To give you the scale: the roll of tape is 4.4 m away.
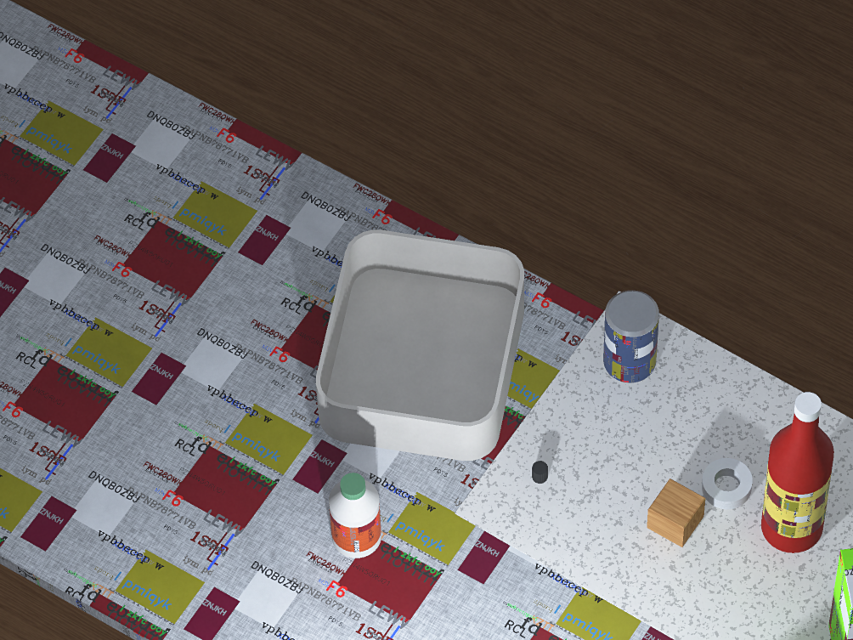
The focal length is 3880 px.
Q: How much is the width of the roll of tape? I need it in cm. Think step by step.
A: Depth = 440.0 cm (as stated)
Edge pixels: (702, 483), (751, 483)
Size in the image = 751 - 702 = 49 px
Actual size = depth * size in the image / focal length = 440.0 * 49 / 3880 = 5.6 cm
